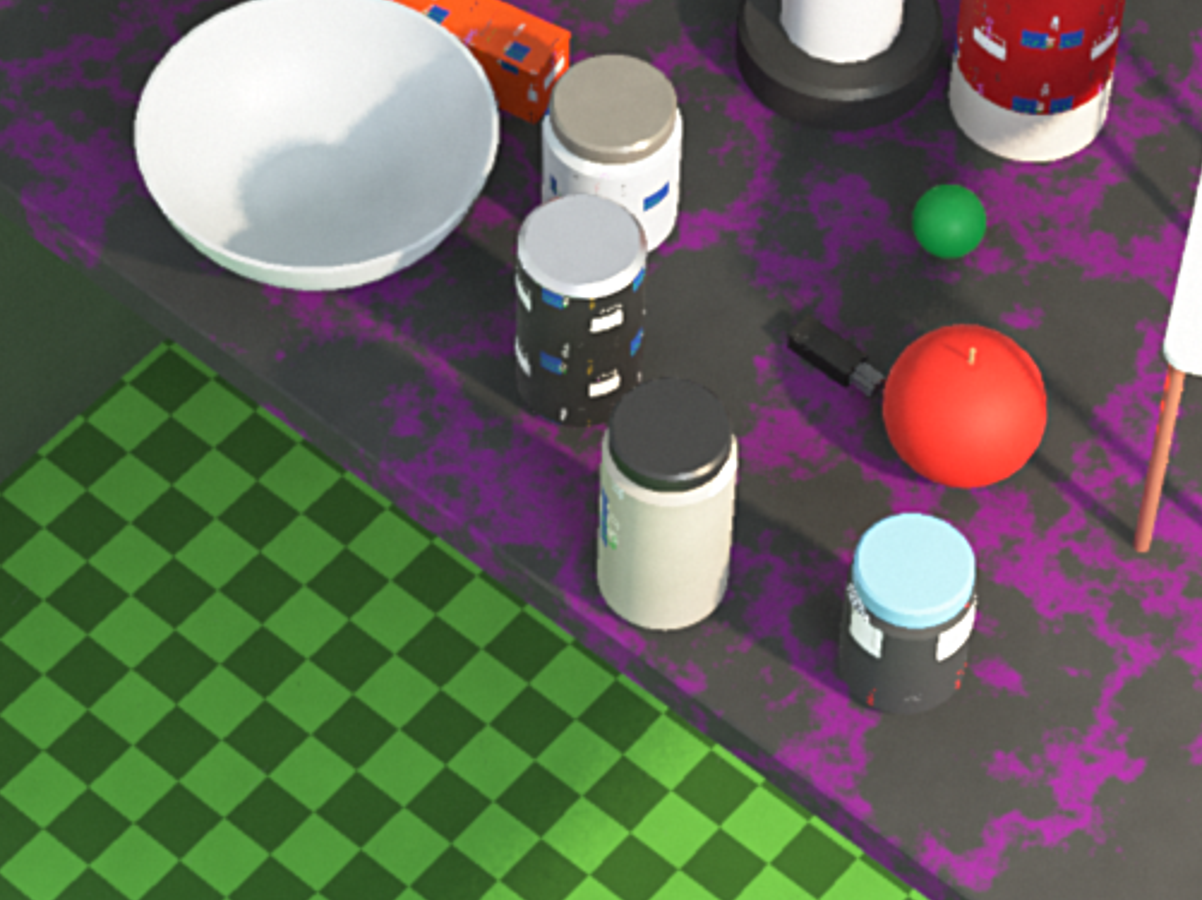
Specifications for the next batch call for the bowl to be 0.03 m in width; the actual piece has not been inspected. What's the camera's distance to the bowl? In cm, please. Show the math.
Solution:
Real size: about 17.7 cm
Opposite edges: (202, 249), (431, 20)
Apparent size = sqrt((431 - 202)^2 + (249 - 20)^2) = 324 px
Focal length: about 4510 px
Distance = focal length * real size / apparent size = 4510 * 17.7 / 324 = 246.4 cm
